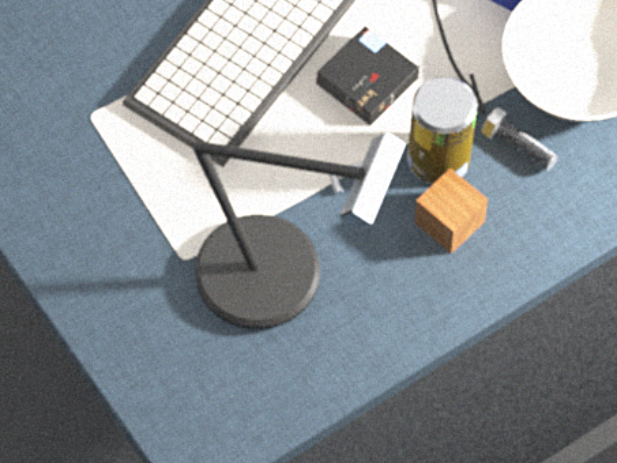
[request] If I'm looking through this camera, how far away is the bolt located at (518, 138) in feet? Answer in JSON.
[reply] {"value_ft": 10.4}
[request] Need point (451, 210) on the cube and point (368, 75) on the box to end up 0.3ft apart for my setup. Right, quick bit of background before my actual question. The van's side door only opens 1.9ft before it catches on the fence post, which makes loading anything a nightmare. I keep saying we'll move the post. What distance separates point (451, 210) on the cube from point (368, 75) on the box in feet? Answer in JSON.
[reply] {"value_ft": 0.6}
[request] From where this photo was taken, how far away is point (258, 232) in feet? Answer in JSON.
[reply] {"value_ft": 10.3}
